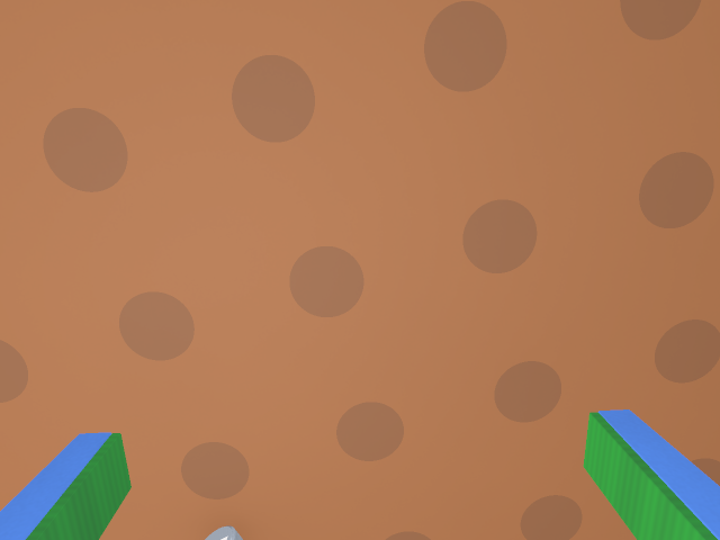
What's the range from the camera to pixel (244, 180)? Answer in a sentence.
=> The camera is 0.12 m from pixel (244, 180).
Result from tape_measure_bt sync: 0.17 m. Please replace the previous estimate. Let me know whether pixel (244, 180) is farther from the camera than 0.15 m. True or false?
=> true
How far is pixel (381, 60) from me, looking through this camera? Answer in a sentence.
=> The camera is 0.16 m from pixel (381, 60).
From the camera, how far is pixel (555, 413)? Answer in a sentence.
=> It's 0.2 m away.
